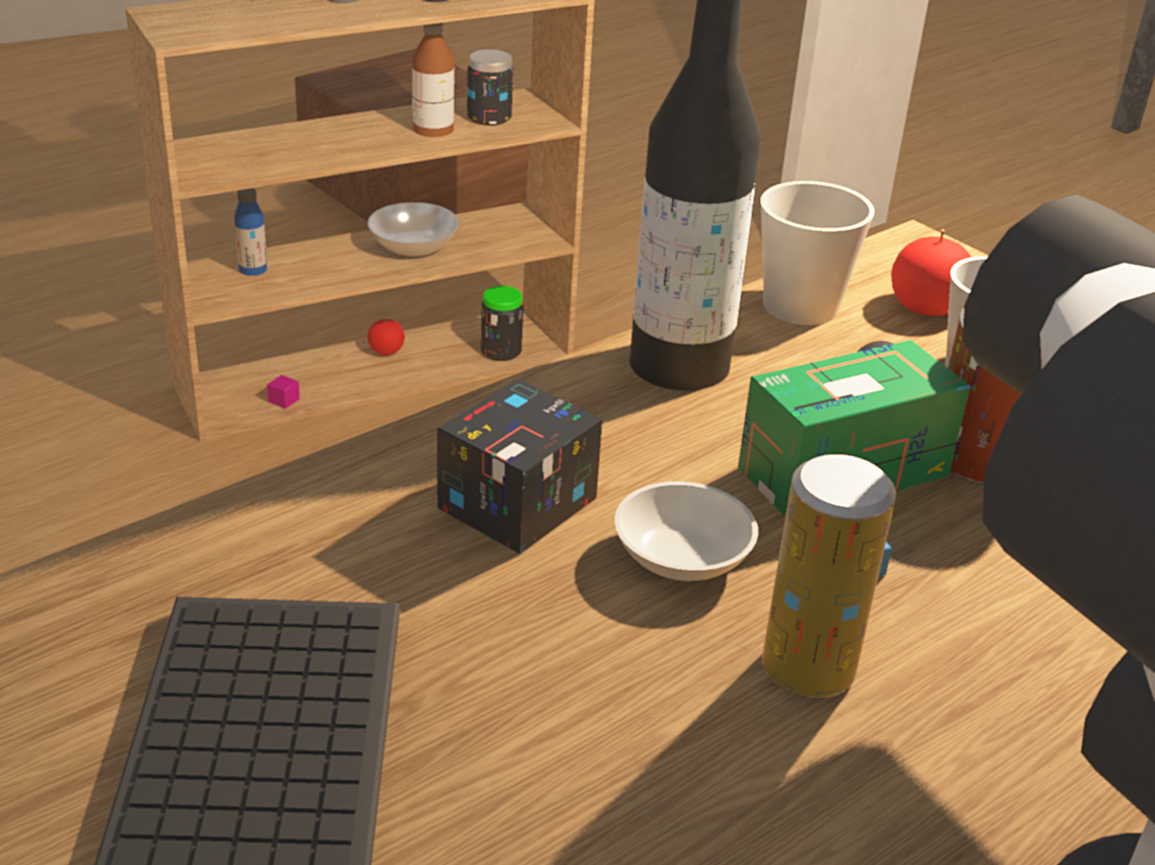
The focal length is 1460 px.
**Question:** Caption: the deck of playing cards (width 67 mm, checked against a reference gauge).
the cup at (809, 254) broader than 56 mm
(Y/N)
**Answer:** Y

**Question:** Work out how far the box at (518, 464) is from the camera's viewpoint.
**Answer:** ~876 mm

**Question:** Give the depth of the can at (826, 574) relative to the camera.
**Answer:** ~756 mm

